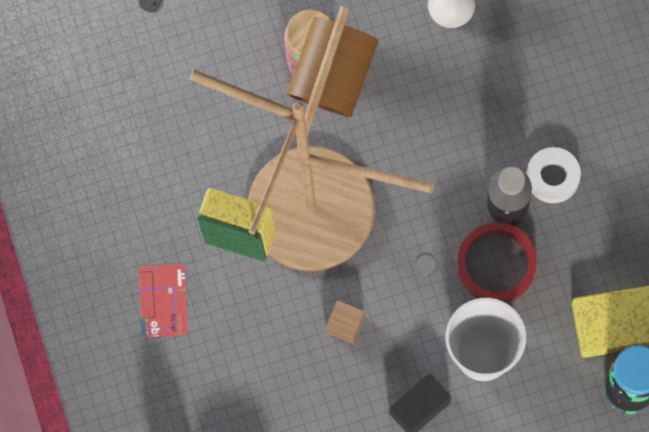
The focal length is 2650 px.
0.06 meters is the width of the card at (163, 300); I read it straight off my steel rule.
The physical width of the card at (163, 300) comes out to 0.06 meters.
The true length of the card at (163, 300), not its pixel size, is 0.1 meters.
